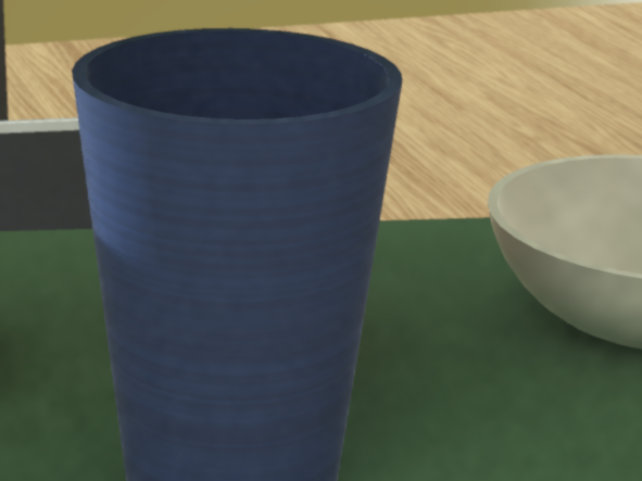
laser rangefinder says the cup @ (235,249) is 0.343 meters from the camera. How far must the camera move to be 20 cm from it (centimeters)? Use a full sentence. That comes to 14.3 cm.
